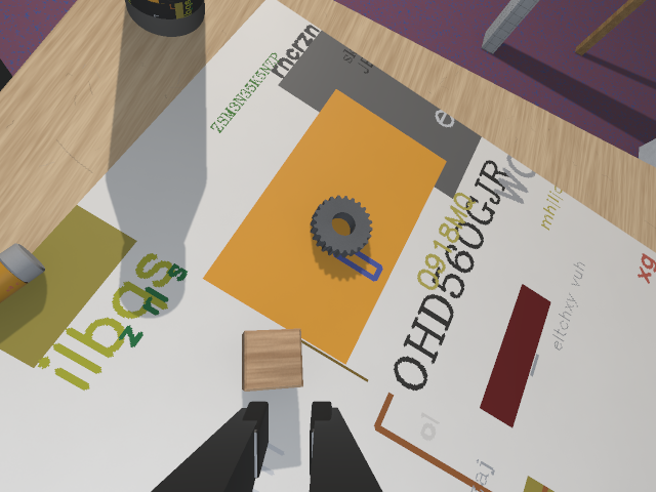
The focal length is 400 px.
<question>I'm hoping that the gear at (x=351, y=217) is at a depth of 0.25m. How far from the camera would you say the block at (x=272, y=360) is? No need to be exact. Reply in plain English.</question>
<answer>Approximately 0.2m.</answer>
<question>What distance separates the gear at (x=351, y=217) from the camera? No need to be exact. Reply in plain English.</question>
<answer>0.26m from the camera.</answer>
